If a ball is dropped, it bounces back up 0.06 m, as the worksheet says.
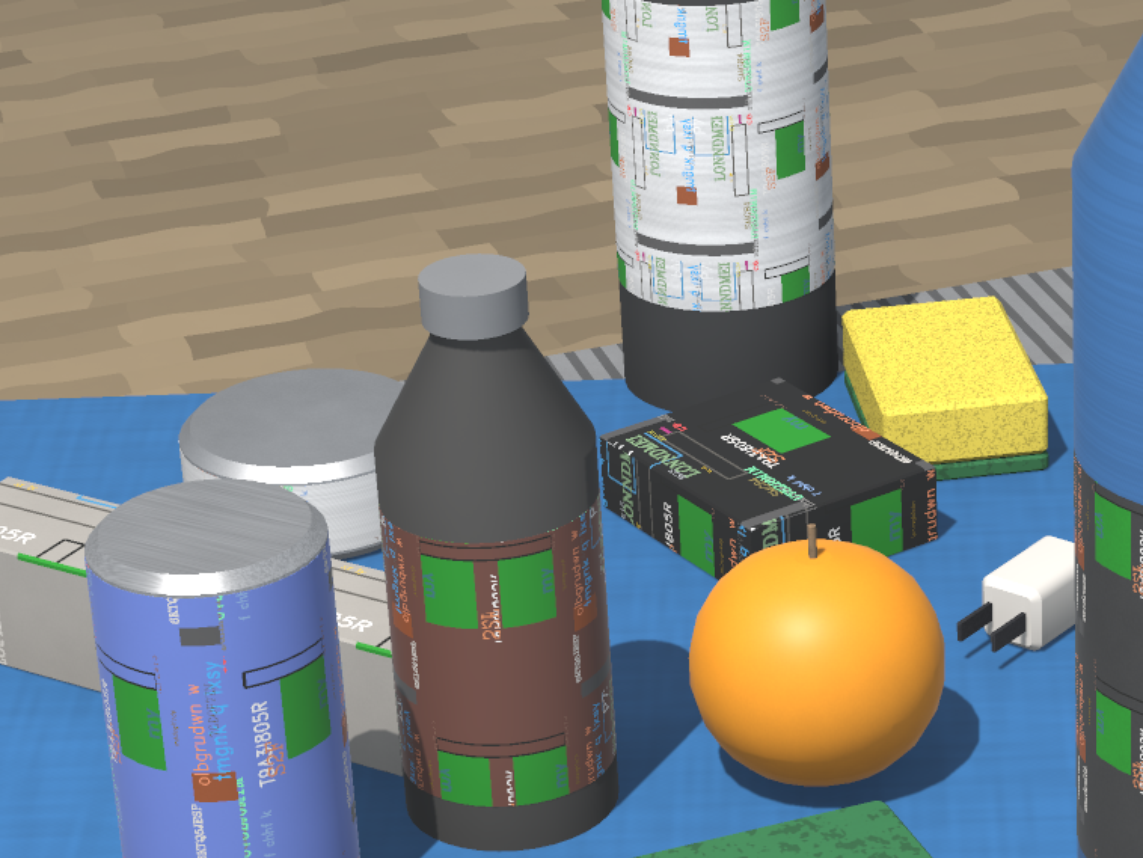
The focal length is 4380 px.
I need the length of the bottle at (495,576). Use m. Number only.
0.17
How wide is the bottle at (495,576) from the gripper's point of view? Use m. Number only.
0.06
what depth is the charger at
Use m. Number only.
1.35
